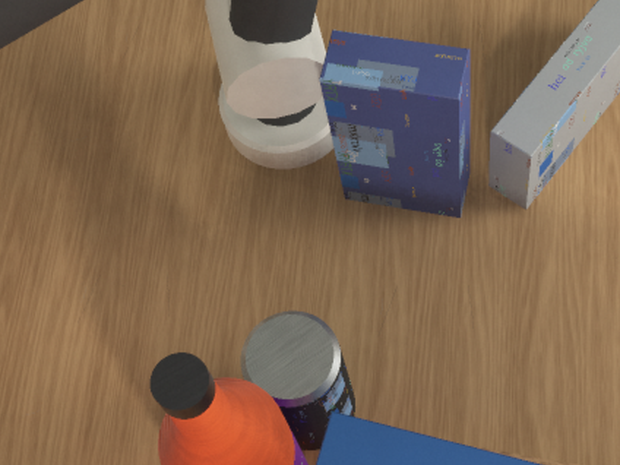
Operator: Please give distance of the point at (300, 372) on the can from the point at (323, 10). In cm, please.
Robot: 37.8
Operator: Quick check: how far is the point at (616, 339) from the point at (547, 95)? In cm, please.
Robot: 18.6
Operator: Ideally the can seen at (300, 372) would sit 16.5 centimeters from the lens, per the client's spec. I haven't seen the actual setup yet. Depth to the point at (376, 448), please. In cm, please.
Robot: 62.5
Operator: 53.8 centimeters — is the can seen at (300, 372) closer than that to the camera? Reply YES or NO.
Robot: NO
